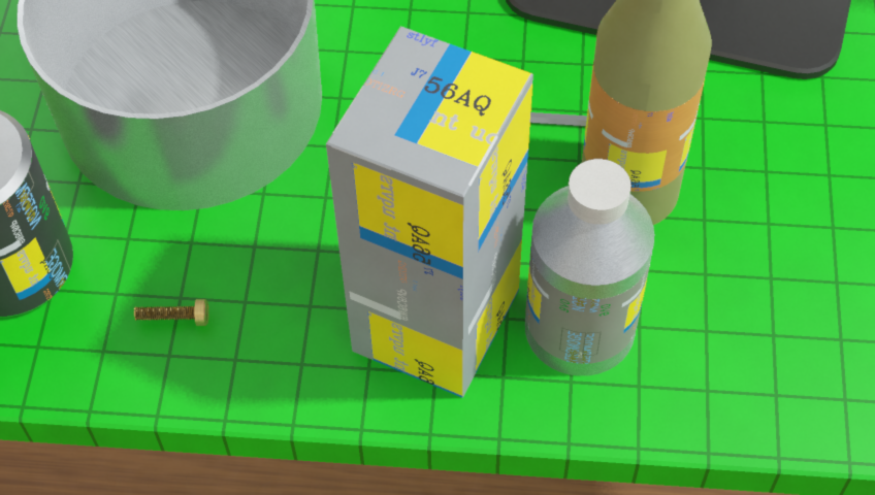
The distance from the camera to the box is 0.684 m.
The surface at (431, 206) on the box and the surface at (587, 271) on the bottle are 0.109 m apart.
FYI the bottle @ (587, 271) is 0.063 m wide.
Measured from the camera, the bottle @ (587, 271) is 0.782 m away.
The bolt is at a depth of 0.885 m.
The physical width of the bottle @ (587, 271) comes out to 0.063 m.
